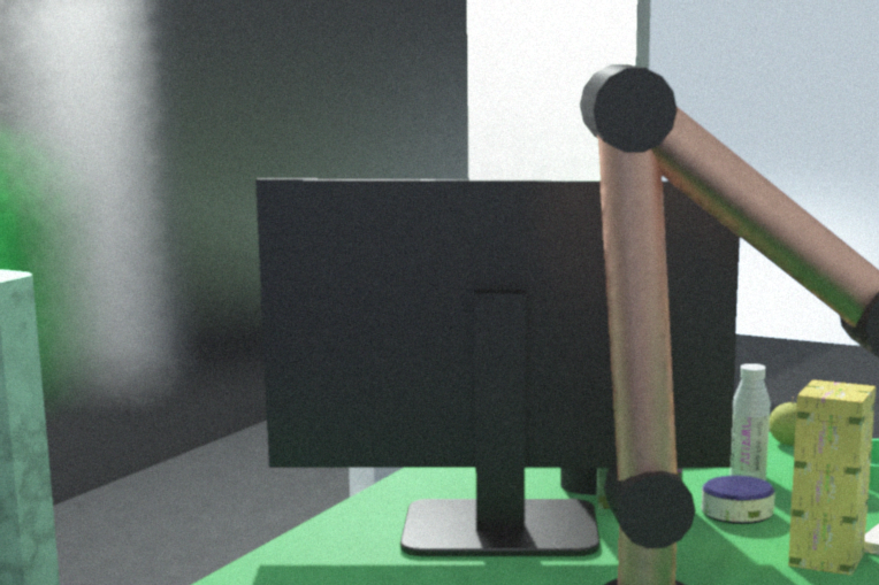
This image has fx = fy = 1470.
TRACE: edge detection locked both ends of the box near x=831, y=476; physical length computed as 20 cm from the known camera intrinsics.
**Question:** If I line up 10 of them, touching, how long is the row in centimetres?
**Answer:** 200

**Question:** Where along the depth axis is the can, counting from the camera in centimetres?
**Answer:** 169

